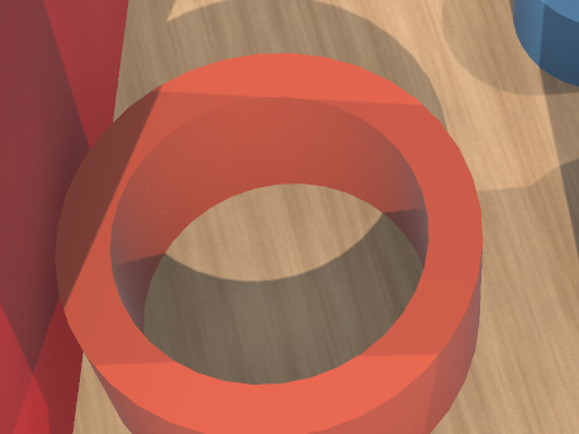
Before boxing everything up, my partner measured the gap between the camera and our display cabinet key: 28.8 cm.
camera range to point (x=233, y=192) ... 44.8 cm
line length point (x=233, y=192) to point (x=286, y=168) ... 1.7 cm
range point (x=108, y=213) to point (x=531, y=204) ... 11.8 cm
